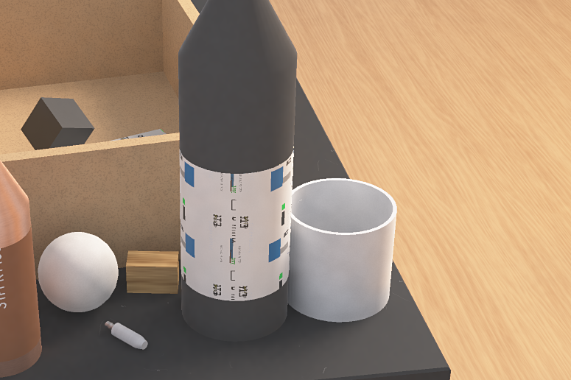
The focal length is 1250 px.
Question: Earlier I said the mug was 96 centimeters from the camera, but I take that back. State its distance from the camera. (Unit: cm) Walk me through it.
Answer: Physical size ≈ 12.3 cm
Edge pixels: (339, 321), (345, 179)
Size in pixels = √((345 − 339)² + (321 − 179)²) = 142 px
Depth = focal length × physical size / size in pixels = 1250 × 12.3 / 142 = 108.3 cm
